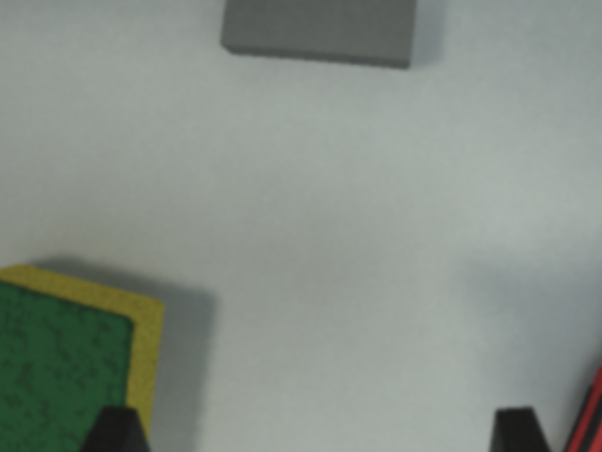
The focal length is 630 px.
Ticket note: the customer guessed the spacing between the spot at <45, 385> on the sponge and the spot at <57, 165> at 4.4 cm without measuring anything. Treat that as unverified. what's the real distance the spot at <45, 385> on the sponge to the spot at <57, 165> About 8.6 cm.
